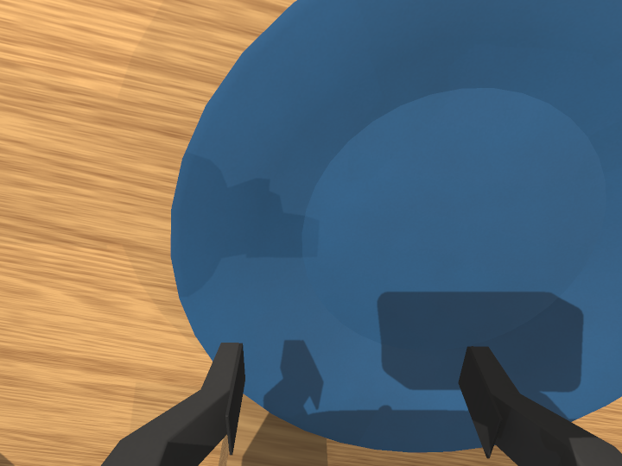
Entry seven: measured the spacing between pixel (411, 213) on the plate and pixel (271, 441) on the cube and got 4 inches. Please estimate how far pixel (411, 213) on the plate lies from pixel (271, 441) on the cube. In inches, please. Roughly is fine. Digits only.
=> 4
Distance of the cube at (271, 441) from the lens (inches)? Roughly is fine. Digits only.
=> 7
